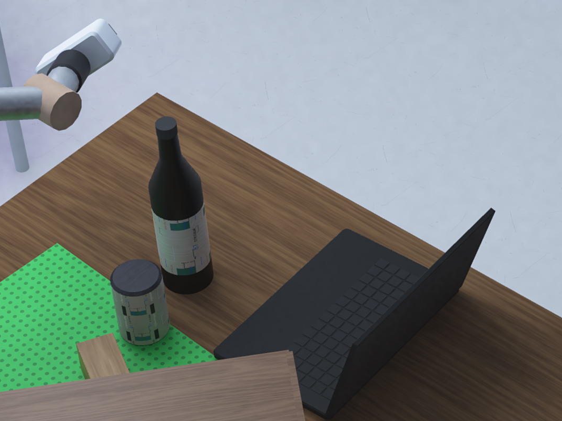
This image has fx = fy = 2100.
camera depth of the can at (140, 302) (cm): 297
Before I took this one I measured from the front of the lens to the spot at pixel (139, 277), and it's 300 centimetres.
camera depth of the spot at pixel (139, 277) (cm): 300
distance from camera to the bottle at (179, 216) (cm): 302
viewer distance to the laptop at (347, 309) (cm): 306
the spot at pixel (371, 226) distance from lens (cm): 320
